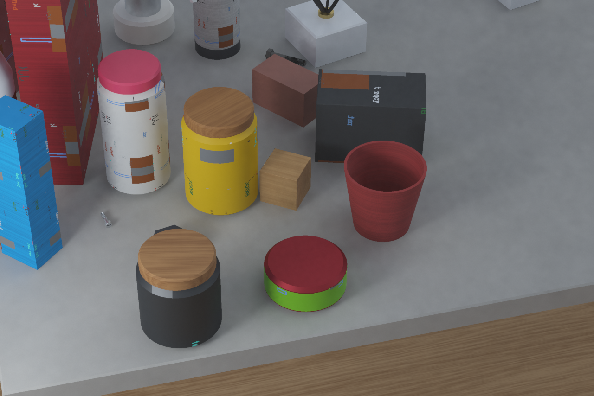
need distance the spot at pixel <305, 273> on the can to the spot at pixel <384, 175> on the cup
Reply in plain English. I'd say 0.17 meters.
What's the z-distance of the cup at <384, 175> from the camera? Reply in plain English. It's about 1.46 meters away.
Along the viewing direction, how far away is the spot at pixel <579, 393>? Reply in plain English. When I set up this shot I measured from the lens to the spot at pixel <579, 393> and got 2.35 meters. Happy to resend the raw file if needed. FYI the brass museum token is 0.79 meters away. That's given as 2.35 meters.
